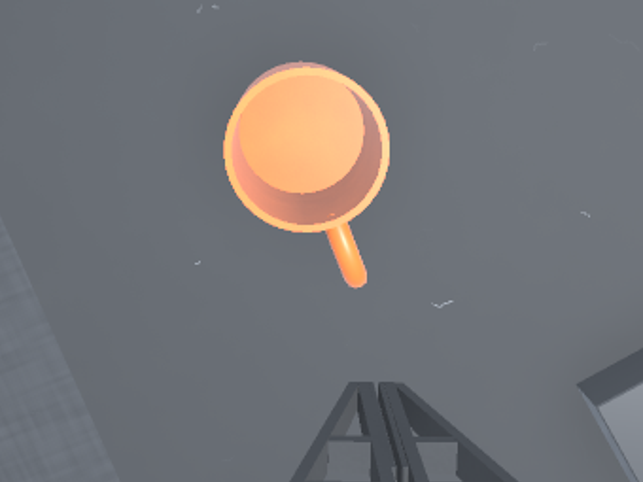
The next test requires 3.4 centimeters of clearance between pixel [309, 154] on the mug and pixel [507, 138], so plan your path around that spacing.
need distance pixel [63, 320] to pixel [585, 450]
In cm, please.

Approx. 28 centimeters.

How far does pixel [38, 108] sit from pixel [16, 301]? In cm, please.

Approx. 9.8 centimeters.

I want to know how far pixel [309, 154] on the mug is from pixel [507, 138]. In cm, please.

Approx. 9.7 centimeters.

